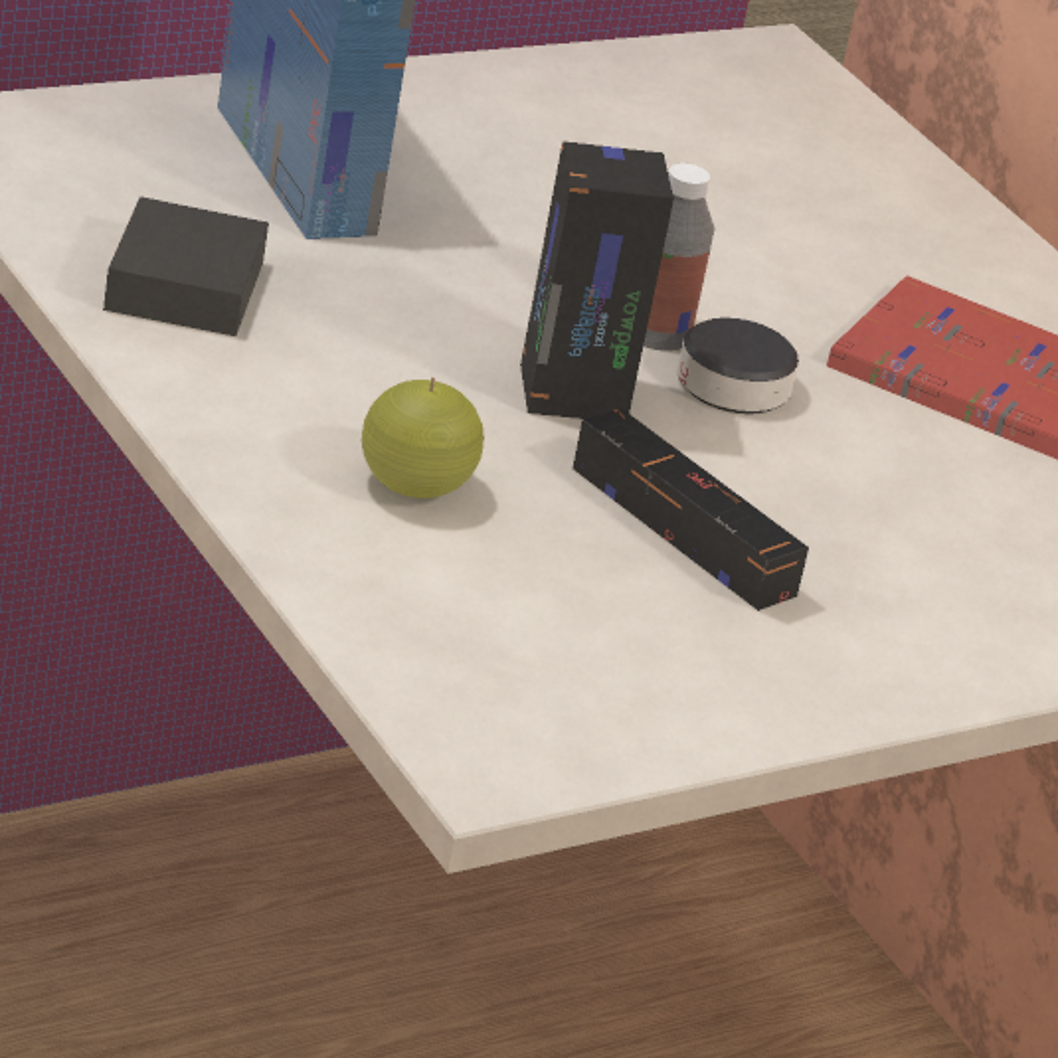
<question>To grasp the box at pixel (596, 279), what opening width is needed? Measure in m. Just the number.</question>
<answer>0.08</answer>
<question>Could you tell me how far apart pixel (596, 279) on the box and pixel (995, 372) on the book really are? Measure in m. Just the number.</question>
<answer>0.36</answer>
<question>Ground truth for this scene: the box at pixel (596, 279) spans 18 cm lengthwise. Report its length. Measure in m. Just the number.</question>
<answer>0.18</answer>
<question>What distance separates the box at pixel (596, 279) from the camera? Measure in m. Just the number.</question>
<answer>2.41</answer>
